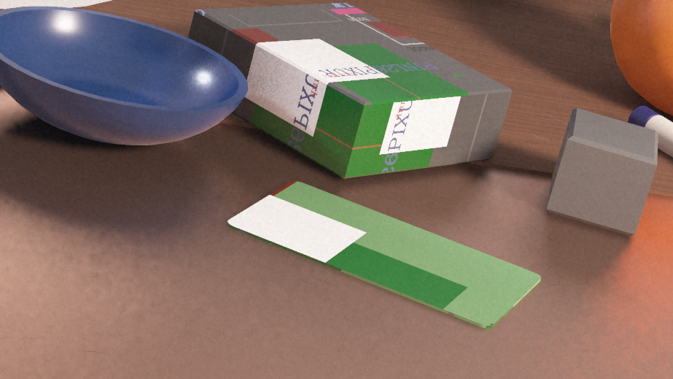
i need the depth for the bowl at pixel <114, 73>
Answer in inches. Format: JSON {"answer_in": 29.8}
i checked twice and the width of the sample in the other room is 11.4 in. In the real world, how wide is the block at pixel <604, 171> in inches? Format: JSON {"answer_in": 1.3}
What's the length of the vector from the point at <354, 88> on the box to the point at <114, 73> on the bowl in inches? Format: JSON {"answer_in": 3.2}
